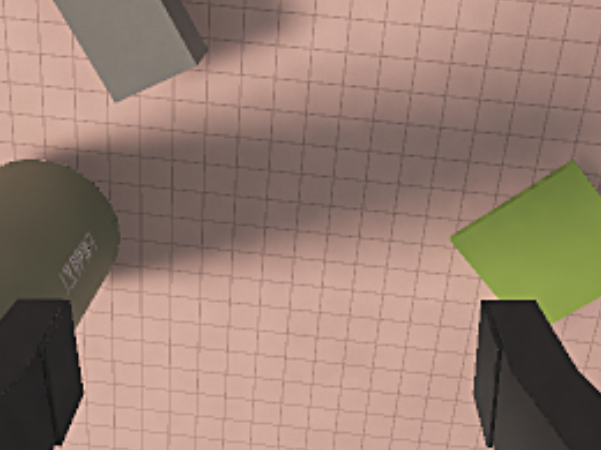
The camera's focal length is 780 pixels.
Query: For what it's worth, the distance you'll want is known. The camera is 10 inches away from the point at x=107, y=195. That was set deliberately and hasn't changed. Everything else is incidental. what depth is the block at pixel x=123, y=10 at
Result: 8 inches.
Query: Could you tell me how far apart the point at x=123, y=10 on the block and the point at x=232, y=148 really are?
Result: 2 inches.
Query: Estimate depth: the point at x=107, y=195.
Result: 10 inches.
